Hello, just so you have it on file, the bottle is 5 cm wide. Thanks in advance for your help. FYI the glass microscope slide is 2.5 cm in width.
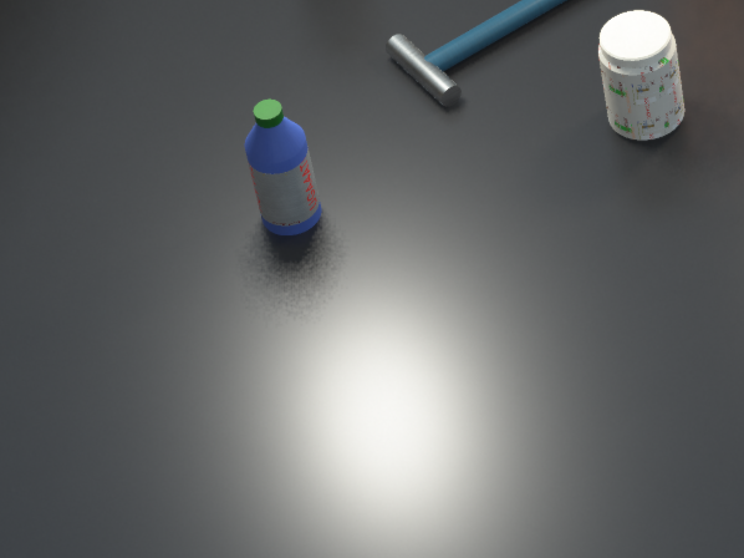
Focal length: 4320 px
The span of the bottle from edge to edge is 5 cm.
